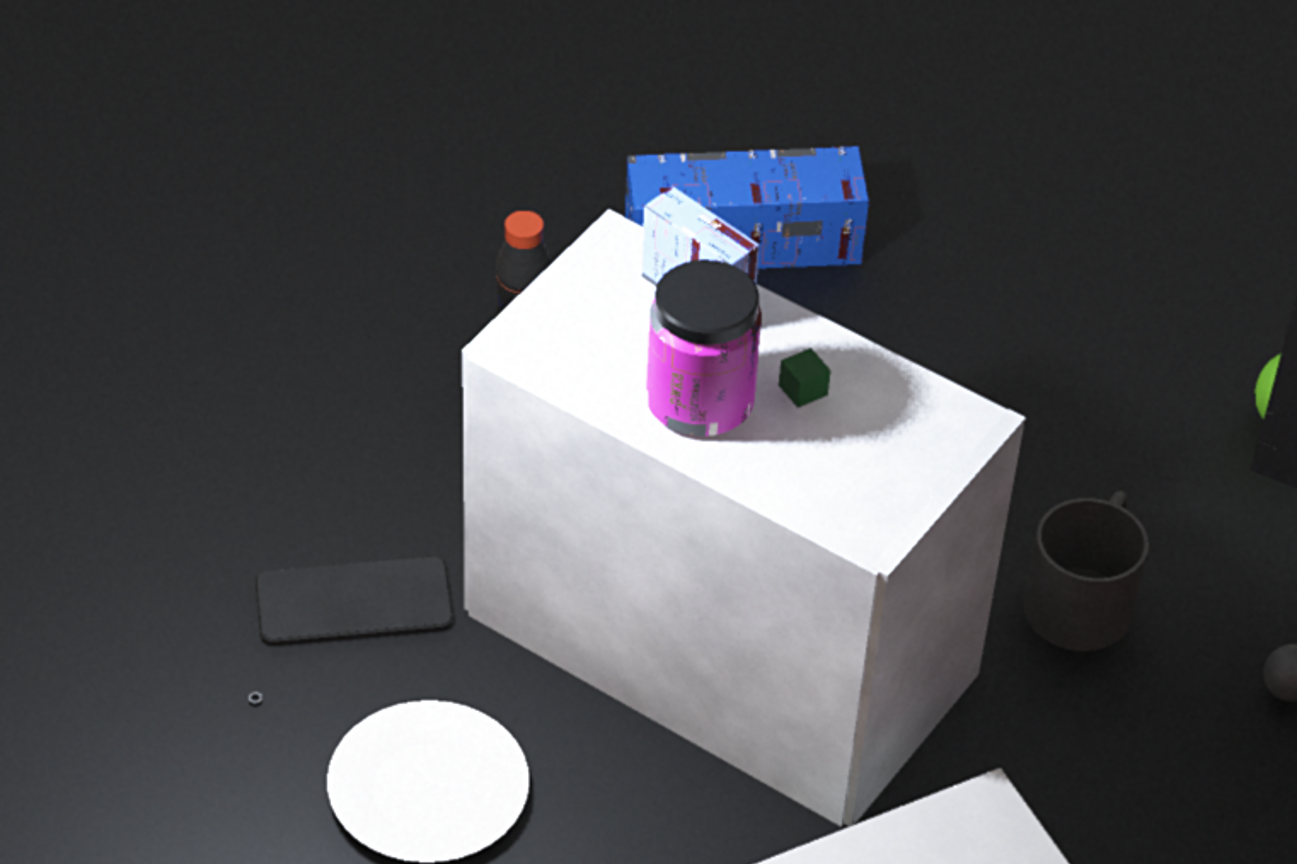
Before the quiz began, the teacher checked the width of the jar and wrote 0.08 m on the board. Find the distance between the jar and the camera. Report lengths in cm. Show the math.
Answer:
Physical span = 8.0 cm (as stated)
Opposite edges: (649, 344), (758, 350)
Span in the image = sqrt((758 - 649)^2 + (350 - 344)^2) = 109 px
Focal length: about 3330 px
Depth = focal length * physical span / span in the image = 3330 * 8.0 / 109 = 244.4 cm
